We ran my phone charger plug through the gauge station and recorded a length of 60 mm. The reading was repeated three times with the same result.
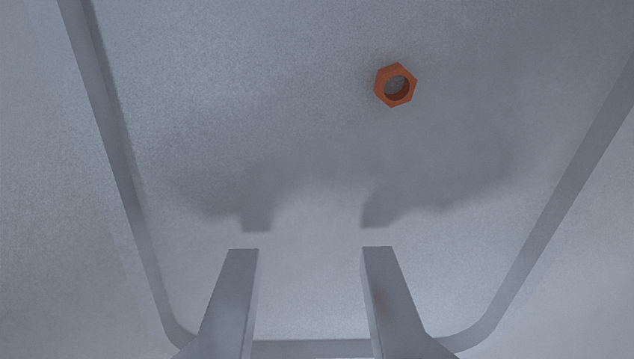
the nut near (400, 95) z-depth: 90 mm
